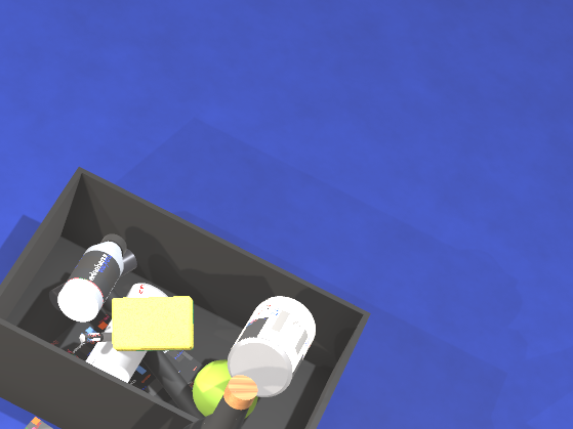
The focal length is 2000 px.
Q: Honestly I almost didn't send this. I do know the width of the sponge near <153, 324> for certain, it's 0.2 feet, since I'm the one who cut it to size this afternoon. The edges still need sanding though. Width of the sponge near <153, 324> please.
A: 0.2 feet wide.
